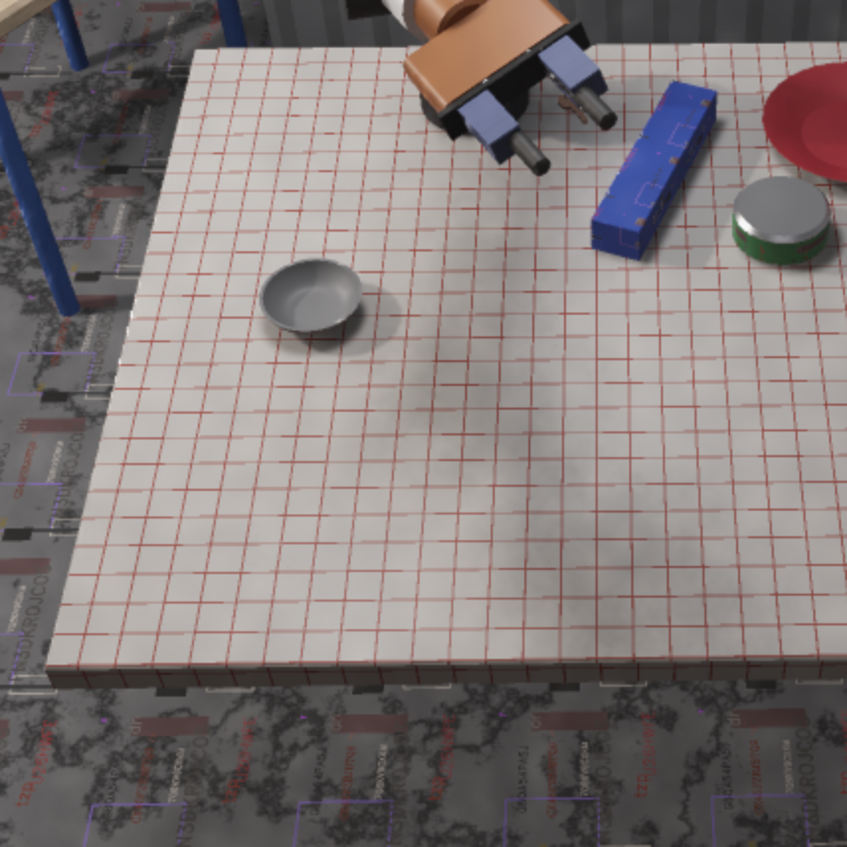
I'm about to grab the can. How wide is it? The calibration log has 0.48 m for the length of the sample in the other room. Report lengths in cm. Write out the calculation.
Distance ≈ 145.0 cm
Opposite edges: (733, 220), (828, 220)
Apparent size = 828 - 733 = 95 px
Focal length ≈ 1680 px
Real size = distance · apparent size / focal length = 145.0 · 95 / 1680 = 8.2 cm
